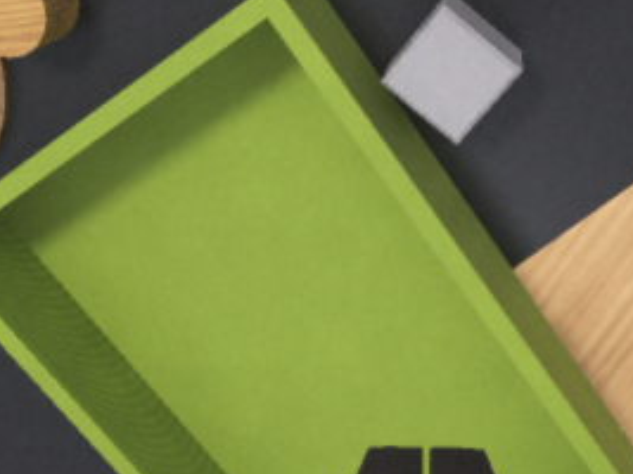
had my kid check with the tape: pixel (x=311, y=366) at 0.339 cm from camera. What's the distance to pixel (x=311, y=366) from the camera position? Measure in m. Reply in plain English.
That 0.339 cm doesn't fit this picture. I'd estimate 0.339 m.
